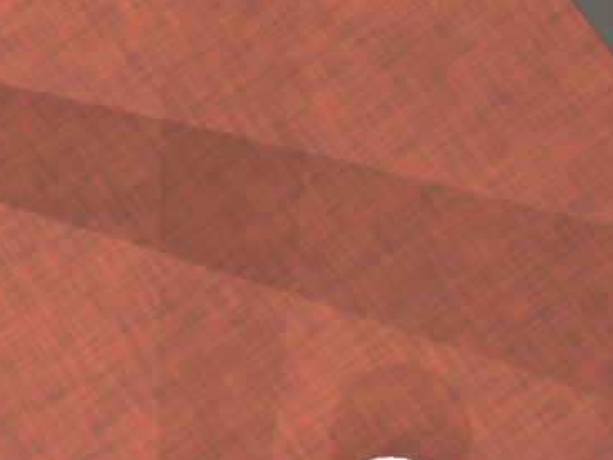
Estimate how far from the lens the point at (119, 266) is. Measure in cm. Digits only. 42.3
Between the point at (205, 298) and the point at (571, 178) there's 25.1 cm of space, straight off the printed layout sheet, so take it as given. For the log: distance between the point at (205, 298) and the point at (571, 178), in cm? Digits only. 25.1
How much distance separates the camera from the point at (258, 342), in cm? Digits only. 43
